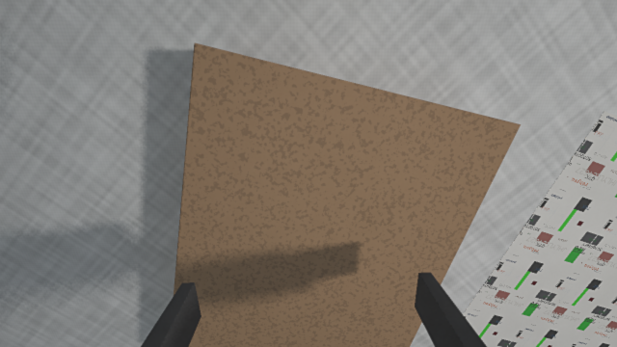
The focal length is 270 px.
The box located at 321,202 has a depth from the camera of 15.4 centimeters.
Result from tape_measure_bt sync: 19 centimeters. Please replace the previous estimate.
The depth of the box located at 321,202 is 19 centimeters.
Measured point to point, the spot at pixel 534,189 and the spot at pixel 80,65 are 40.9 centimeters apart.
